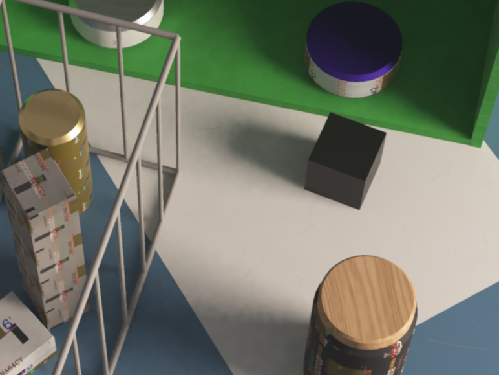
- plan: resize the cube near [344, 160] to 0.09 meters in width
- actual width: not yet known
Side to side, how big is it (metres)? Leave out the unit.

0.06

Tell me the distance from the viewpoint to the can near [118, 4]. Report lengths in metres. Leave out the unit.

1.47

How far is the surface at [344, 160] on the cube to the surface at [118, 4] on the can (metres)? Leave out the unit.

0.25

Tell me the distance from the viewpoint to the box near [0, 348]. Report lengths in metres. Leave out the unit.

1.33

